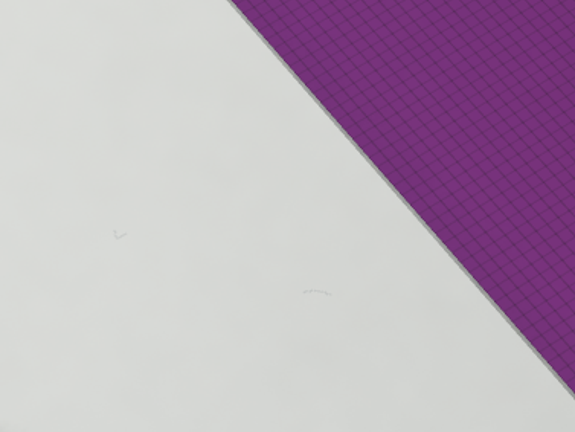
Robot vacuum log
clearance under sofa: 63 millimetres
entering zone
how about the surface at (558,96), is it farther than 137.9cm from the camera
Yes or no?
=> yes
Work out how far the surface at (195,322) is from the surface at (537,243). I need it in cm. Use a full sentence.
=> Measured in 3D, the distance from the surface at (195,322) to the surface at (537,243) is 115.5cm.
